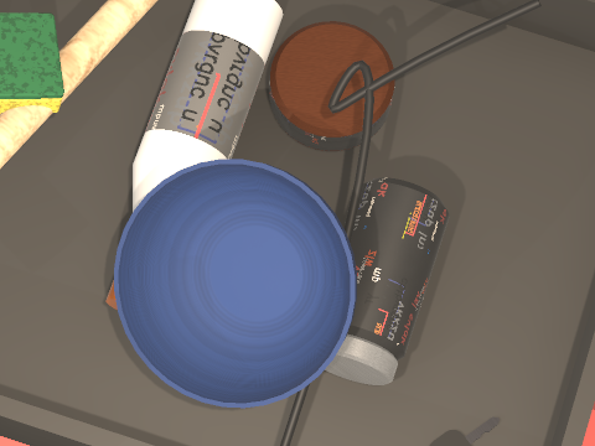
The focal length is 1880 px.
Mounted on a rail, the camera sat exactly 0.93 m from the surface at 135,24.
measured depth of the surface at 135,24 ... 0.93 m
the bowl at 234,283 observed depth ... 0.88 m
